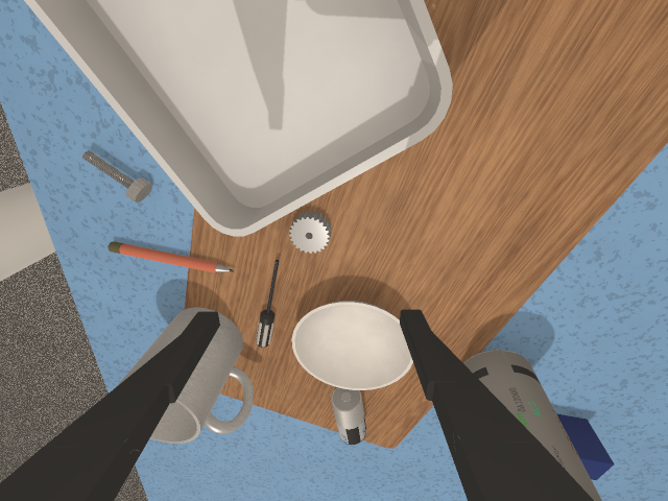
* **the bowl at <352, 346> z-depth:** 0.306 m
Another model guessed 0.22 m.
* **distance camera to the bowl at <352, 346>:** 0.306 m
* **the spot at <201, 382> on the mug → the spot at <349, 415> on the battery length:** 0.153 m
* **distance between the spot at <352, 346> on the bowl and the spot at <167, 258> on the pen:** 0.193 m
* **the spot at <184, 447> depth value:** 0.466 m
